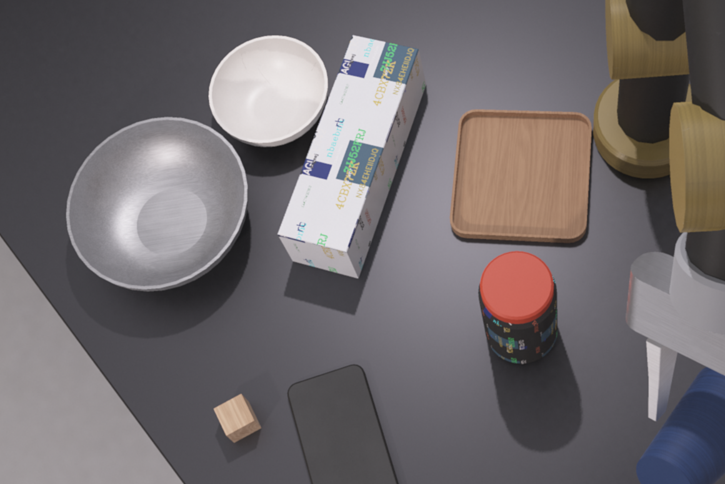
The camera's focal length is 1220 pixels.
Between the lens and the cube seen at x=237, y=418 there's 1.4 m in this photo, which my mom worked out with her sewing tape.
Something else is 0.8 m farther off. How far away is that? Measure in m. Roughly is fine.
2.2 m
